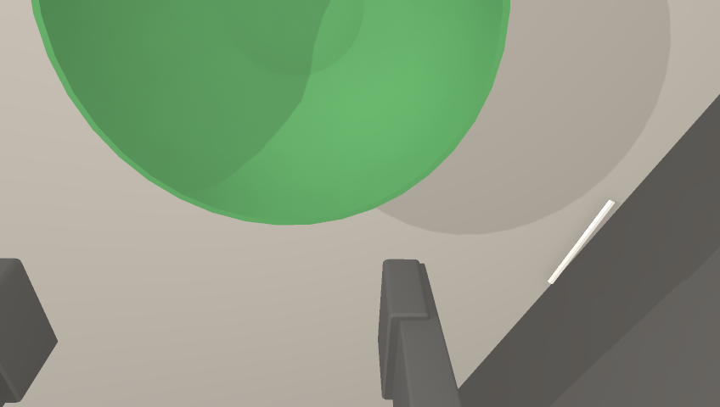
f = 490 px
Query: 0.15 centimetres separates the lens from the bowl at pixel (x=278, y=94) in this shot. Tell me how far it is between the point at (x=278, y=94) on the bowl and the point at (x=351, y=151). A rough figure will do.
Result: 6 centimetres
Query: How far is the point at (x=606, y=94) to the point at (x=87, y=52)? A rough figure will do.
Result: 28 centimetres
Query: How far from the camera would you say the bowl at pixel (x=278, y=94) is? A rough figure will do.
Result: About 28 centimetres, going by the photo. Is 0.15 centimetres a typo?
